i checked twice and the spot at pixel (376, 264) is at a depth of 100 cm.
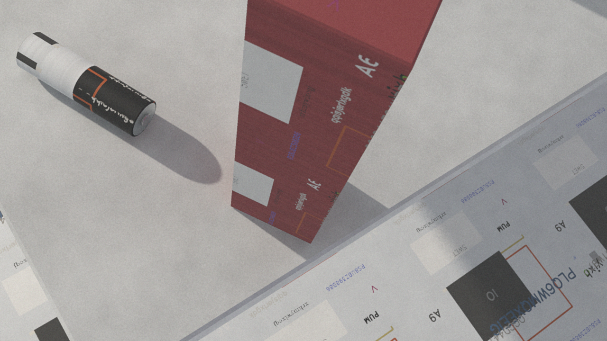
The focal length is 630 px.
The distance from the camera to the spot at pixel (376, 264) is 100 cm.
